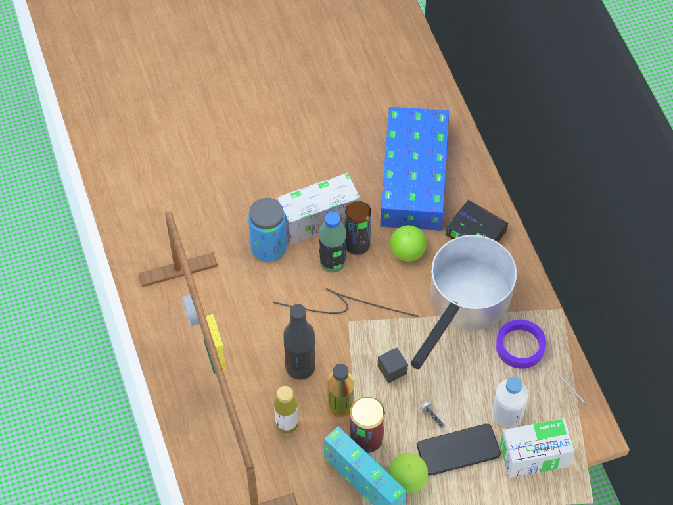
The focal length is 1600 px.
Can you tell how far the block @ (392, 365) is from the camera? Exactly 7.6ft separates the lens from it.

7.6ft from the camera.

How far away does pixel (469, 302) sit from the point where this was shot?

7.9ft.

